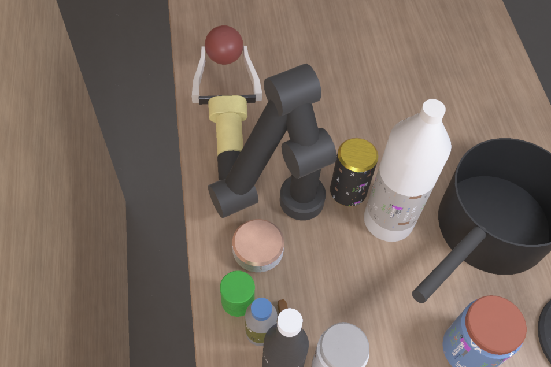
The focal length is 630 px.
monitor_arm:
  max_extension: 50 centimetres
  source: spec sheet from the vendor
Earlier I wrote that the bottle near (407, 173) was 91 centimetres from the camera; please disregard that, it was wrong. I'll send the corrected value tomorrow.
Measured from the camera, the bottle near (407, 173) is 88.5 centimetres away.
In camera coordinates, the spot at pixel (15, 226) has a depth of 92.6 centimetres.
